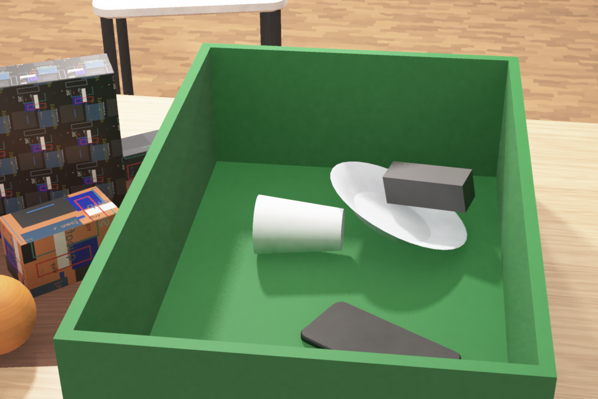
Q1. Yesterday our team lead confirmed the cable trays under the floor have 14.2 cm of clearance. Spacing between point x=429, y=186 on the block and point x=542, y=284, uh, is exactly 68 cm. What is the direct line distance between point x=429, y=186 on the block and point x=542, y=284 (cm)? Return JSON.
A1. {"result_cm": 68}

